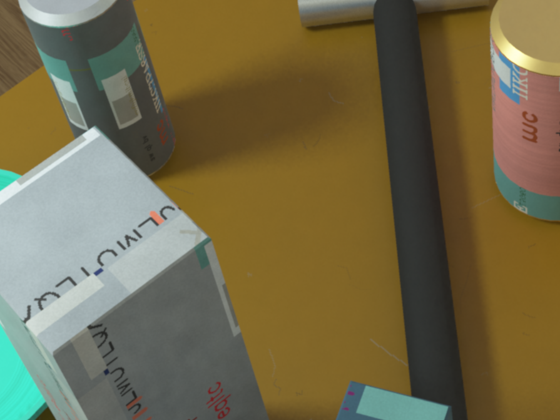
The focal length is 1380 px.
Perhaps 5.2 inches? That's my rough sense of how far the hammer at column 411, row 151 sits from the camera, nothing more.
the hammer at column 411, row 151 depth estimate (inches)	28.4
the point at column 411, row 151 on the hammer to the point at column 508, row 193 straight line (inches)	2.2
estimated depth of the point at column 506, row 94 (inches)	25.6
